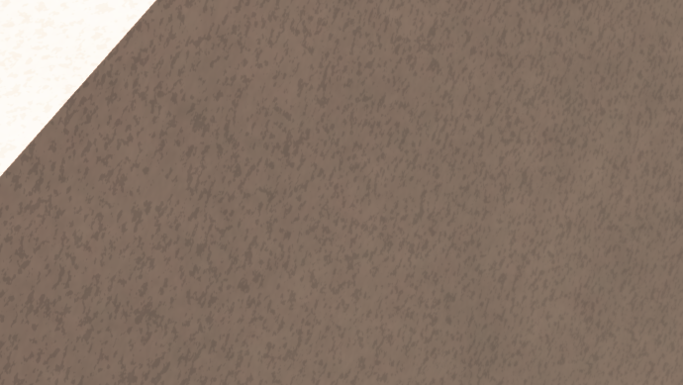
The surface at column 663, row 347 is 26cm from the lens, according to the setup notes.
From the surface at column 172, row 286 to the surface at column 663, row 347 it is 9cm.
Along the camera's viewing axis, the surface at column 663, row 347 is 26cm out.
